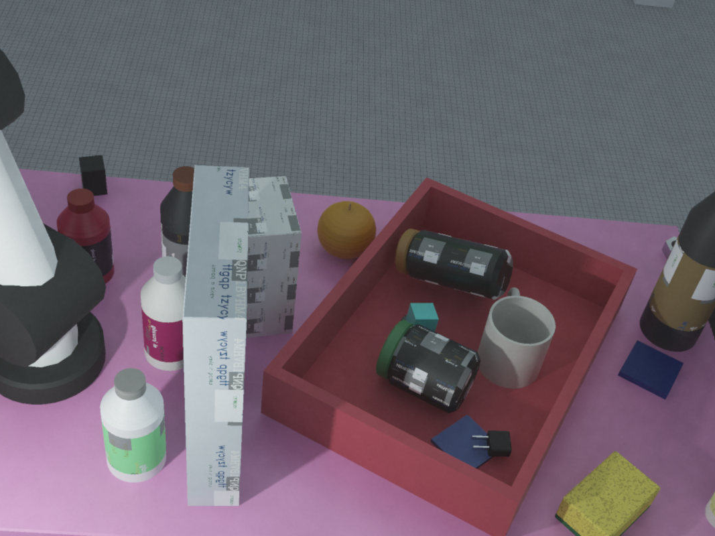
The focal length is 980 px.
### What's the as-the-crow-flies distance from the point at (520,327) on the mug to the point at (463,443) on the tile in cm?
17.9

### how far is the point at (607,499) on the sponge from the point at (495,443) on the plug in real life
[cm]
13.2

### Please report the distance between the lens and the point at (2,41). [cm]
265.2

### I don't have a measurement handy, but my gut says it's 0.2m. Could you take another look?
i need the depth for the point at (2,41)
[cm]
265.2

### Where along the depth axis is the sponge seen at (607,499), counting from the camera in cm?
102.6

